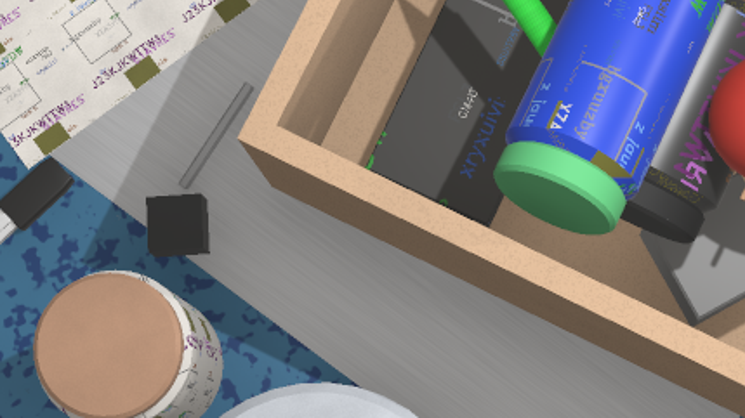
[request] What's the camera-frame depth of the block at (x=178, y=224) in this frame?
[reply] 1296 millimeters
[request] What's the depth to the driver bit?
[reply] 1327 millimeters
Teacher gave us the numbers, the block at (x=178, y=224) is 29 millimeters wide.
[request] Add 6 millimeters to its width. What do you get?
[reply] 35 millimeters
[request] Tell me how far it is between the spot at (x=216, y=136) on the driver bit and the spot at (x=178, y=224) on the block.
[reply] 54 millimeters
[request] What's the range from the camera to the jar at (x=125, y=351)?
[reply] 1172 millimeters
